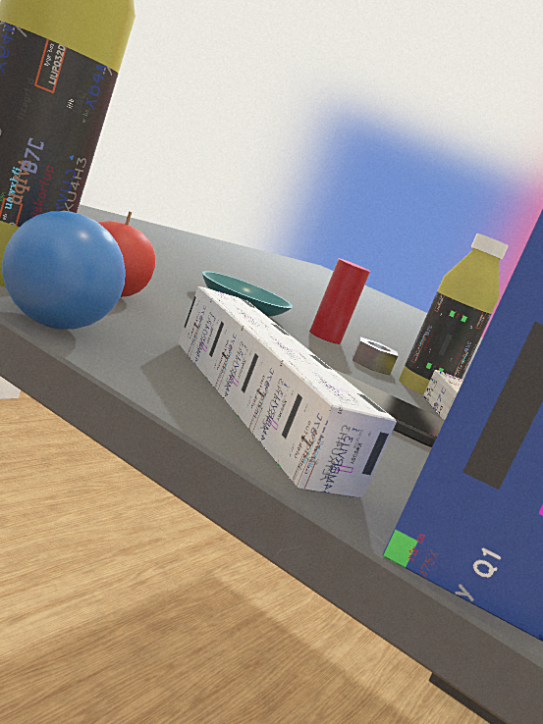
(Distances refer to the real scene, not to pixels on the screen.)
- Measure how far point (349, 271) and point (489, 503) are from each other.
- about 46.5 cm
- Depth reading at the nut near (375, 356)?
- about 66.6 cm
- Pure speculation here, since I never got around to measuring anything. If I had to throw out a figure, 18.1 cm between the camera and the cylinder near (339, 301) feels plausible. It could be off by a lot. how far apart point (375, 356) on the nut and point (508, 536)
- about 40.3 cm
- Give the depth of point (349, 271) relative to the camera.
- about 71.3 cm
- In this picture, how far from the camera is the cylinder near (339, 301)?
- about 72 cm
